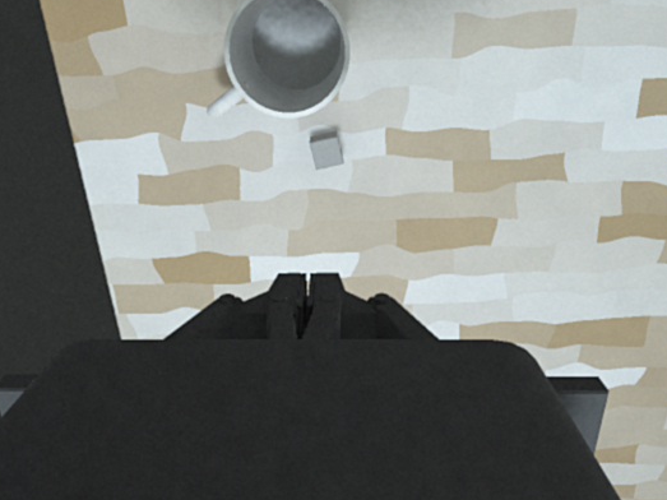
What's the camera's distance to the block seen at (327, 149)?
Roughly 16.5 inches

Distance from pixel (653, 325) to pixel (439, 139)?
Roughly 11.5 inches

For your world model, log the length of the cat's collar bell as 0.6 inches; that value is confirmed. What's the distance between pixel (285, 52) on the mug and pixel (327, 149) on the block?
Roughly 3.2 inches

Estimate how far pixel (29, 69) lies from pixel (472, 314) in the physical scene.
Roughly 49.7 inches

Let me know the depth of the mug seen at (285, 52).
Roughly 16 inches

